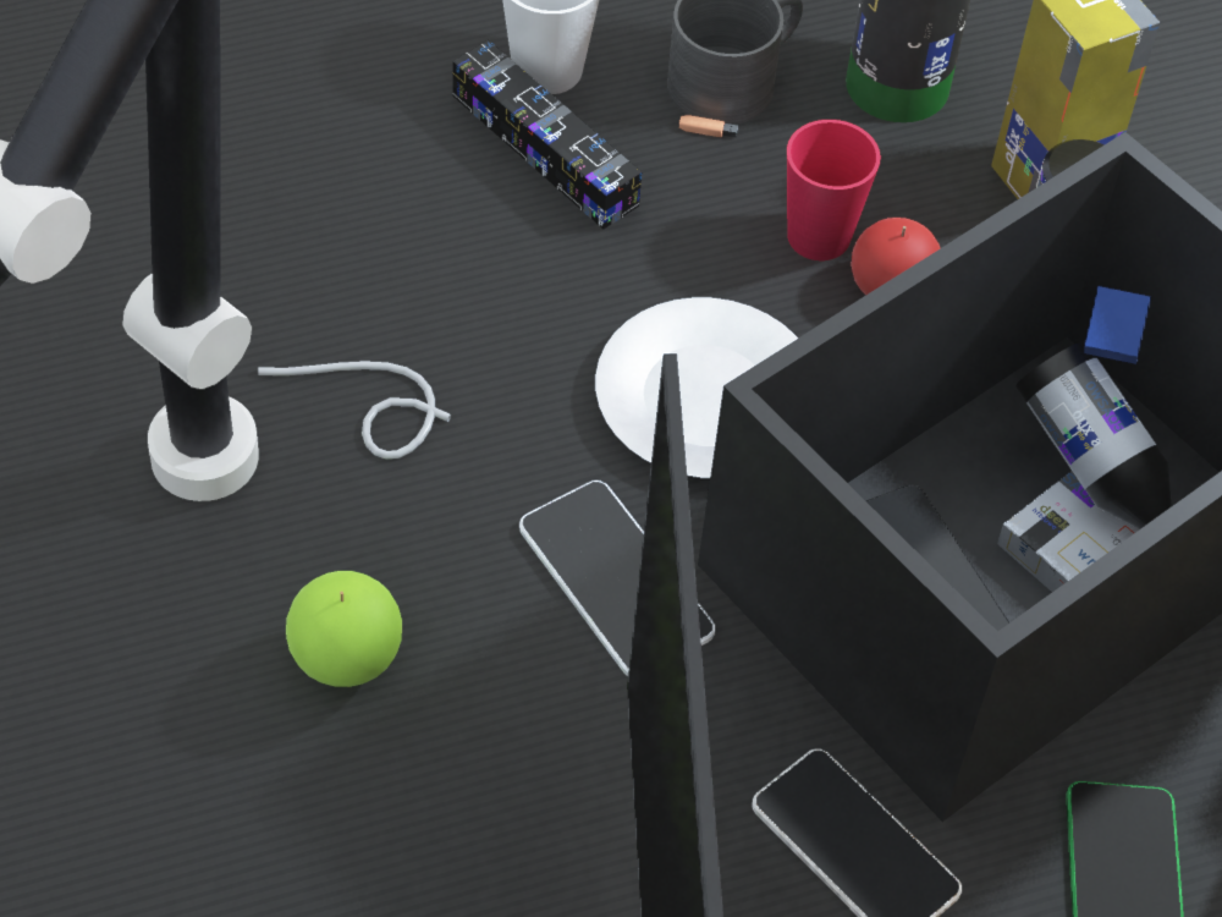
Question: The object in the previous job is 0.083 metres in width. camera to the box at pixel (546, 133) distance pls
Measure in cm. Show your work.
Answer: True span: about 5.5 cm
Edges: (523, 158), (568, 108)
Apparent span = sqrt((568 - 523)^2 + (158 - 108)^2) = 67 px
Focal length: about 2540 px
Distance = focal length * true span / apparent span = 2540 * 5.5 / 67 = 208.5 cm
